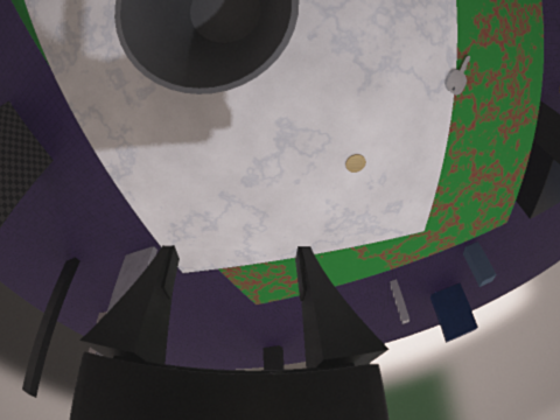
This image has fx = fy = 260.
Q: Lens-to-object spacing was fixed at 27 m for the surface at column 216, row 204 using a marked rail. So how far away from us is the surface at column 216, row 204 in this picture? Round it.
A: It looks closer to 27 centimeters, so I'd double-check that 27 m.
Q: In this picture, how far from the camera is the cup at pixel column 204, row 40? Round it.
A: 15 centimeters.
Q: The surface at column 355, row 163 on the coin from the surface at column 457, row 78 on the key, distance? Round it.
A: 14 centimeters.
